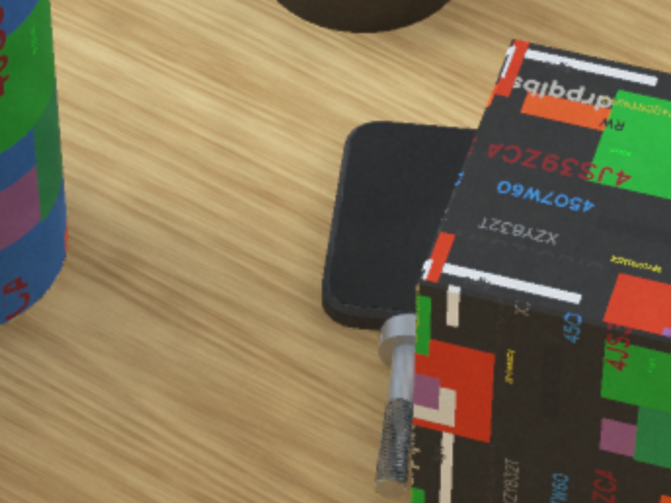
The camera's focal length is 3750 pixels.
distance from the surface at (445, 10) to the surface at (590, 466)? 318 millimeters
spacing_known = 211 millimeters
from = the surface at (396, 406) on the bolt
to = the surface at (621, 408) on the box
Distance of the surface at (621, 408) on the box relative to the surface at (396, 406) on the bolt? 211 millimeters
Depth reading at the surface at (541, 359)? 714 millimeters
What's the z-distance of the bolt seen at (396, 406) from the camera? 925 millimeters
